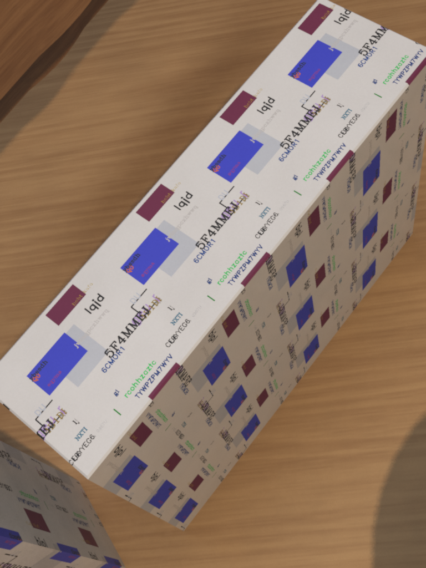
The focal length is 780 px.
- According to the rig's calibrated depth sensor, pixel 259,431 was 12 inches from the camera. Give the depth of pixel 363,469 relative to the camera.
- 11.6 inches
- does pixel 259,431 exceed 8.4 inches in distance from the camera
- Yes
